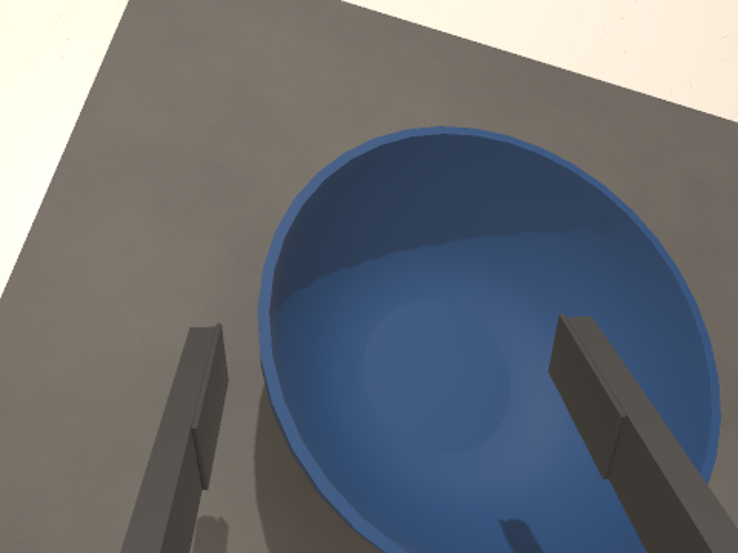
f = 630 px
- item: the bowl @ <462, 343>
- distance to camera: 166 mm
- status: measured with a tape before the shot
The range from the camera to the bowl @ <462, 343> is 166 mm.
